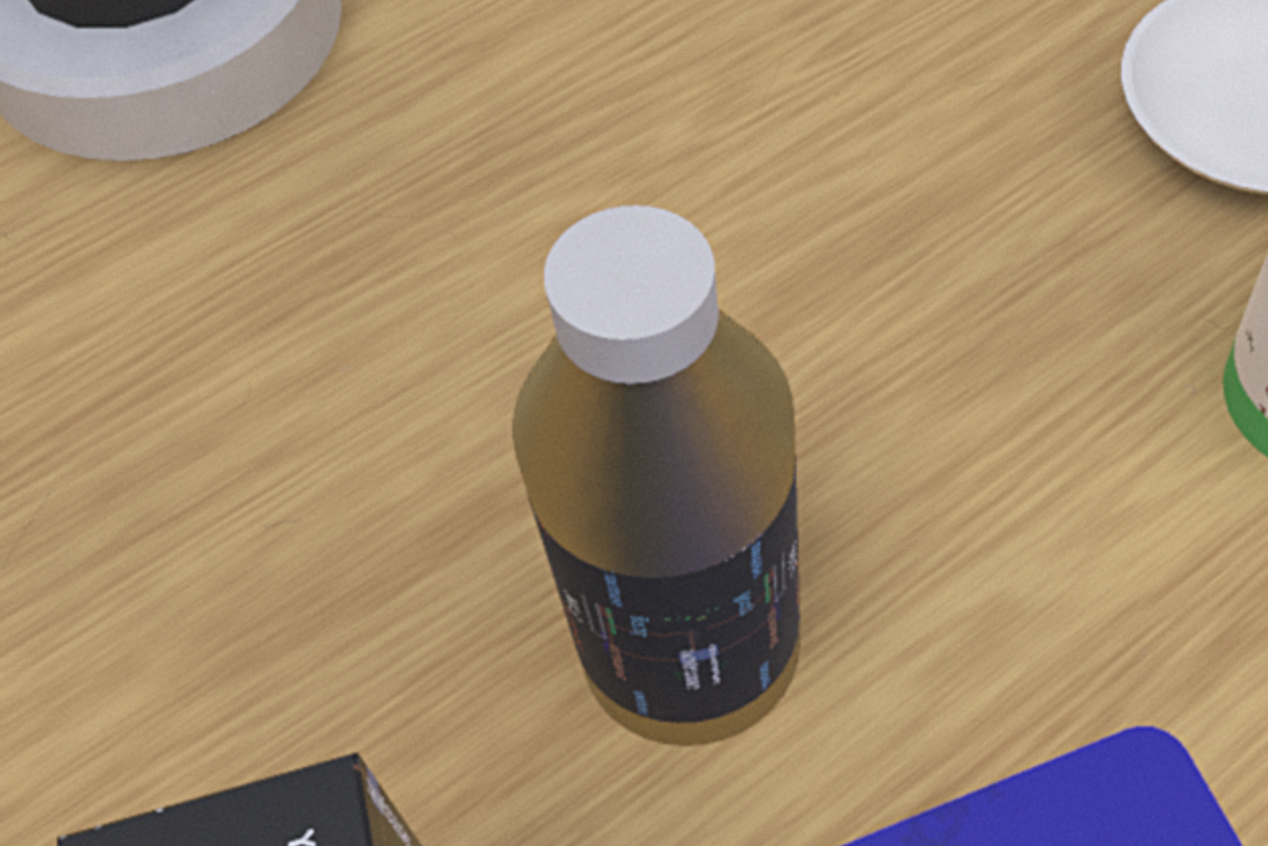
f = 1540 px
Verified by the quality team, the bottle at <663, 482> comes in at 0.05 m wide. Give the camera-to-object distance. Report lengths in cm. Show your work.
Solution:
Actual size = 5.0 cm (your figure)
Opposite edges: (524, 480), (794, 471)
Size in the image = √((794 − 524)² + (480 − 471)²) = 270 px
Depth = focal length × actual size ÷ size in the image = 1540 × 5.0 ÷ 270 = 28.5 cm
